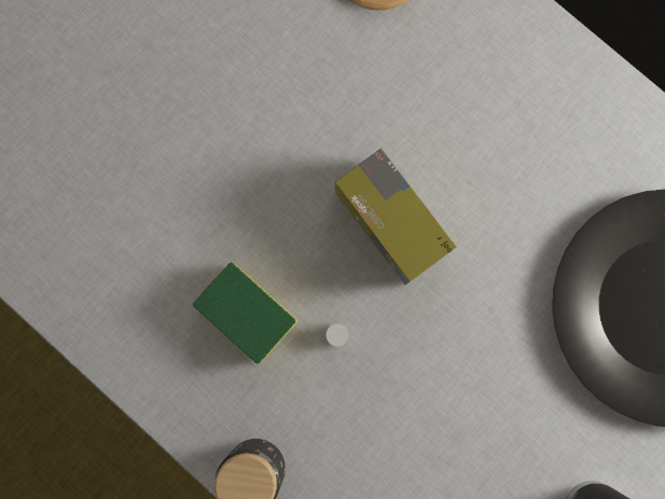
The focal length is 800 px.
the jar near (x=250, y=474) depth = 78.2 centimetres.
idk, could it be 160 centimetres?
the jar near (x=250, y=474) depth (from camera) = 78.2 centimetres.
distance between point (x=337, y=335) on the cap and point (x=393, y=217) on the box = 14.7 centimetres.
